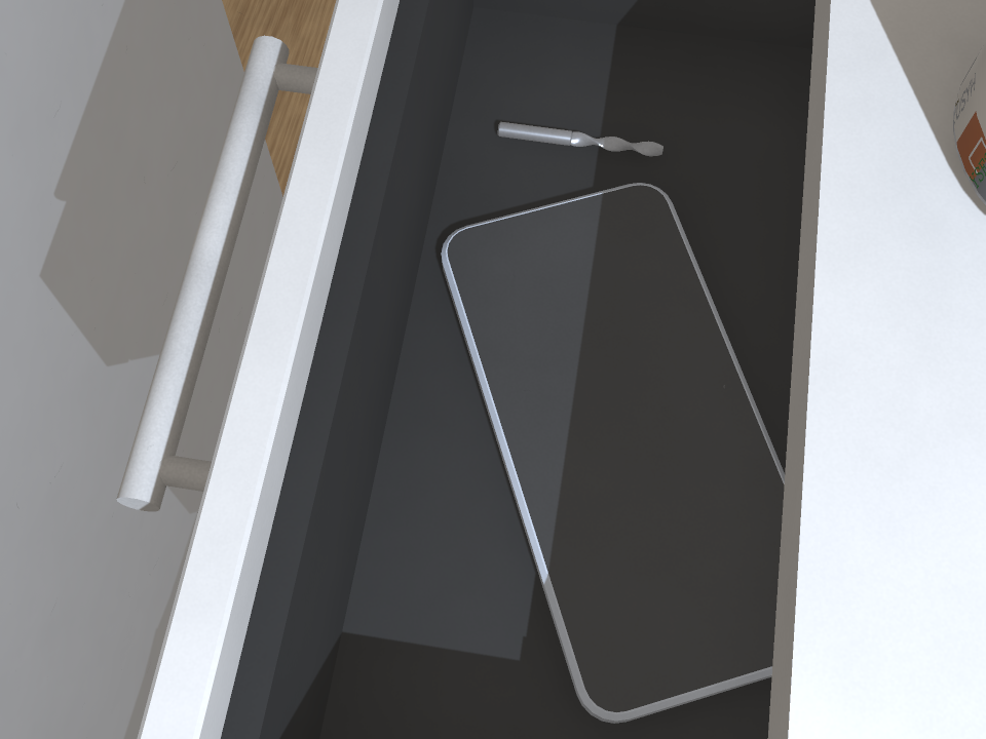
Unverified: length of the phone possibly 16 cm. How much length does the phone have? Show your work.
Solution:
Depth ≈ 35.0 cm
Endpoints: (560, 201), (715, 694)
Span in the image = sqrt((715 - 560)^2 + (694 - 201)^2) = 517 px
Focal length ≈ 1190 px
True span = depth * span in the image / focal length = 35.0 * 517 / 1190 = 15.2 cm
